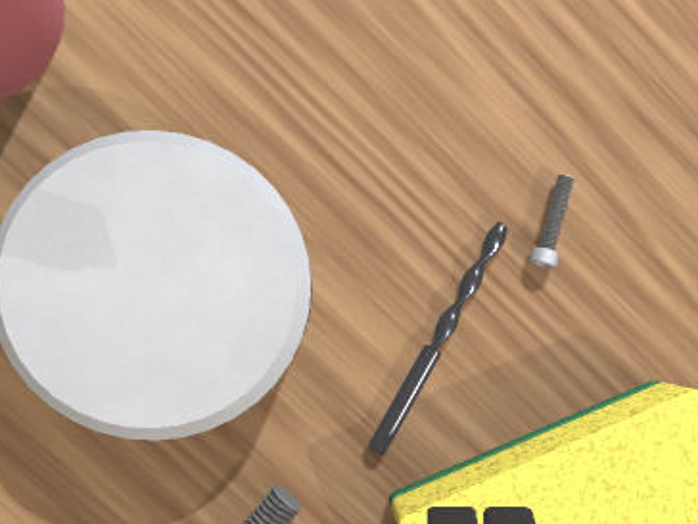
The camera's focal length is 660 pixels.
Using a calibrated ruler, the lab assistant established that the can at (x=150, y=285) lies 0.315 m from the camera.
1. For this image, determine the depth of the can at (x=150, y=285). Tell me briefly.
The depth is 0.315 m.
